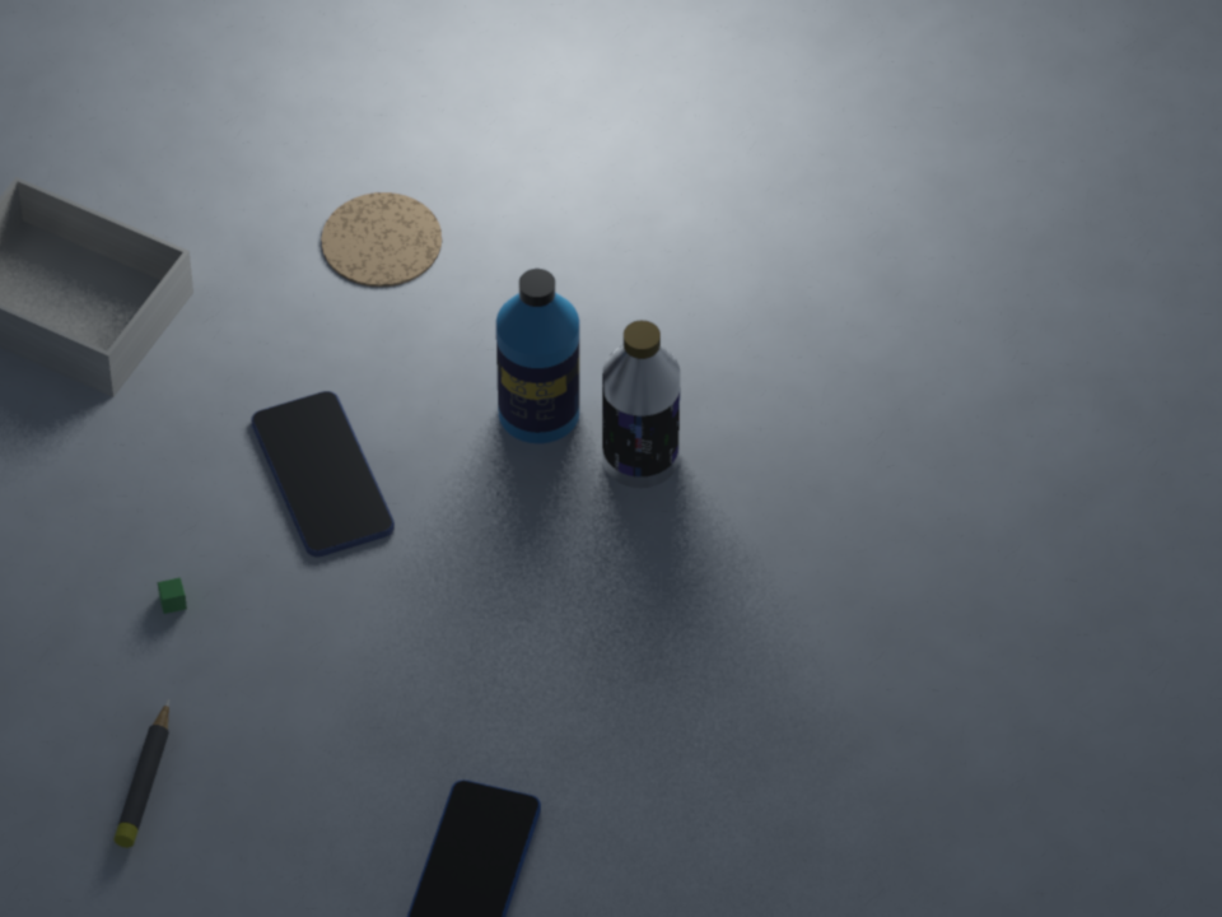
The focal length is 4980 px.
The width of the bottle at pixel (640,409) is 6 cm.
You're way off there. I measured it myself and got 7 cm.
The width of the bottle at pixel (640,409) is 7 cm.
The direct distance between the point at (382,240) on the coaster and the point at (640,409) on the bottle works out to 41 cm.
